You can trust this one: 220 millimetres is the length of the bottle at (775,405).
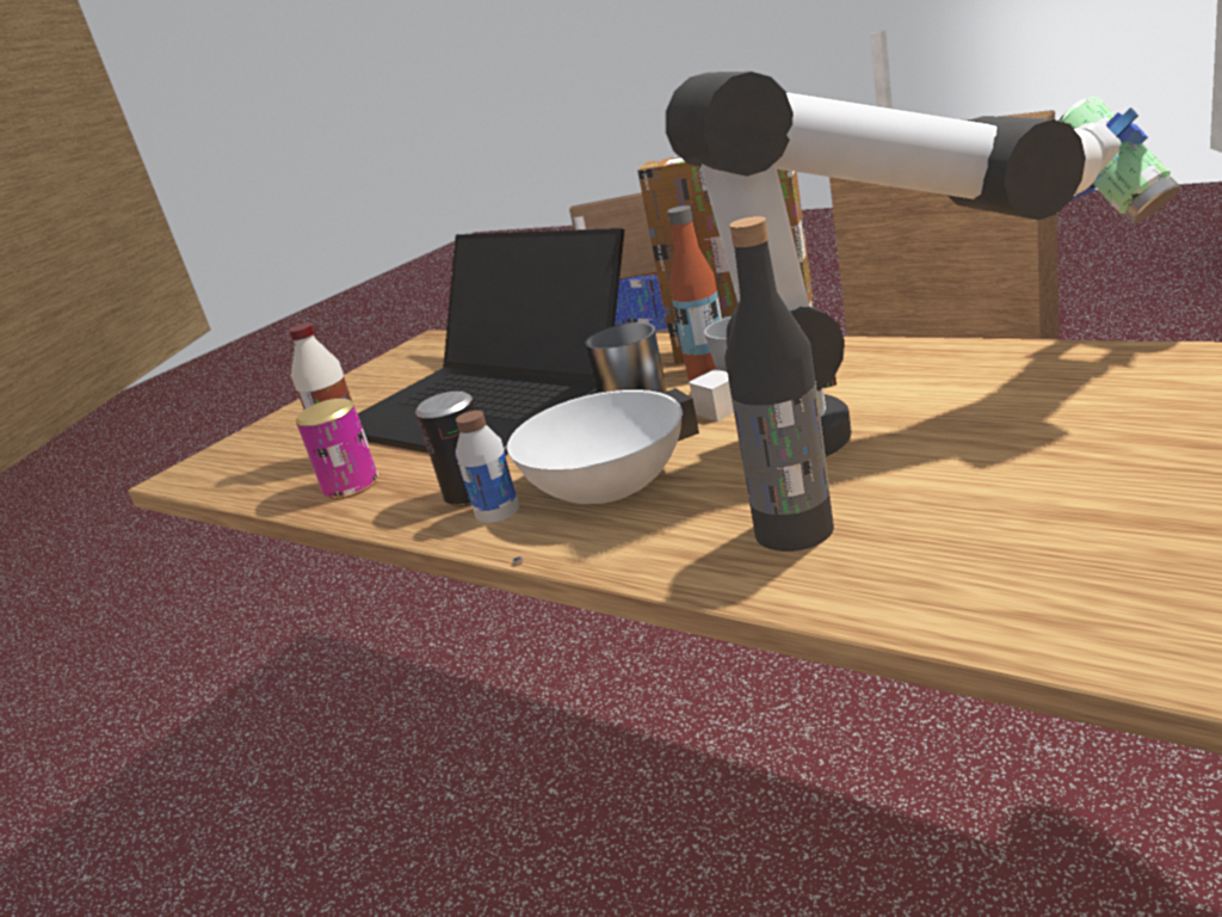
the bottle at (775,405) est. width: 53 millimetres
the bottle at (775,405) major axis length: 220 millimetres
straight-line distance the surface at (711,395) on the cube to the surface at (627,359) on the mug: 83 millimetres
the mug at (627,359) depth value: 870 millimetres
